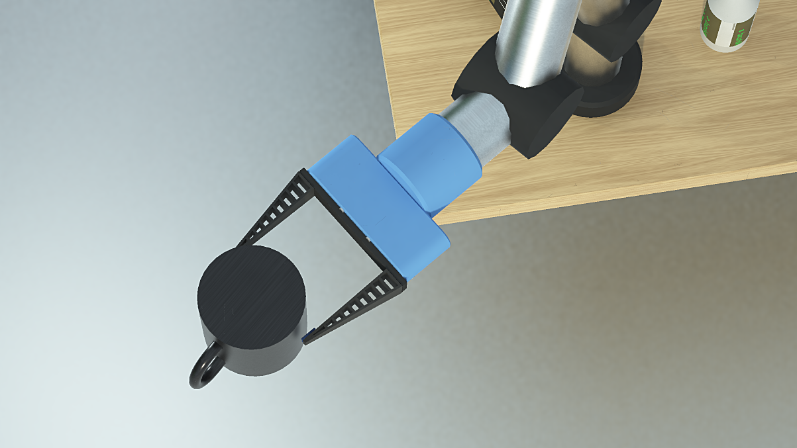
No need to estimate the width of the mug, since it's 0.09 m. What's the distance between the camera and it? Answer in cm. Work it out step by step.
Real size ≈ 9.0 cm (as stated)
Edges: (199, 314), (306, 324)
Size in the image = sqrt((306 - 199)^2 + (324 - 314)^2) = 107 px
Focal length ≈ 2470 px
Distance = focal length * real size / size in the image = 2470 * 9.0 / 107 = 207.8 cm
